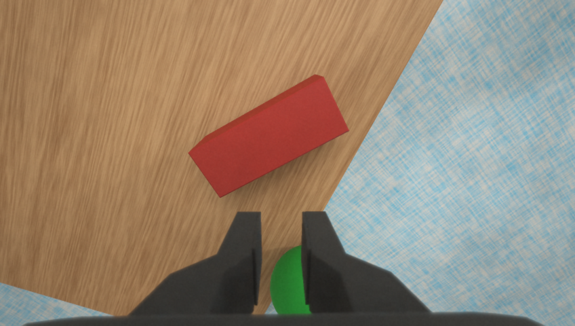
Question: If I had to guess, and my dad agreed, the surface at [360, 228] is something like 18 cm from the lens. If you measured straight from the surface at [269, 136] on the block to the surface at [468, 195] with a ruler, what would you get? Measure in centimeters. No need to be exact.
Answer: 18 cm

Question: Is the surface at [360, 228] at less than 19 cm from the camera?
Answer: no

